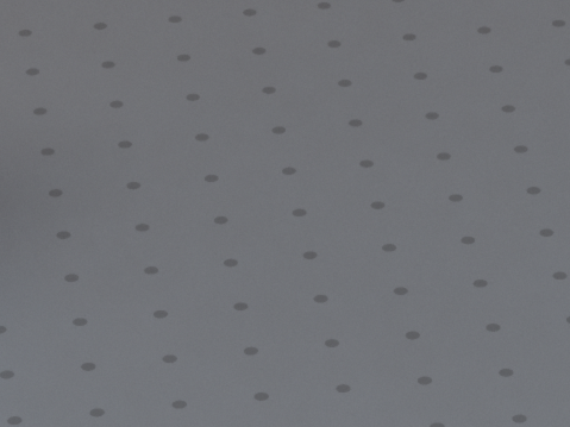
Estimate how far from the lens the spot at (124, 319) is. 153 centimetres.
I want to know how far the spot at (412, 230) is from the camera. 156 centimetres.
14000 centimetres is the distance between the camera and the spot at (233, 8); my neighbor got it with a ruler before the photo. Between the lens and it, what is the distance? Roughly 165 centimetres. The 14000 centimetres figure must have the wrong number or unit.
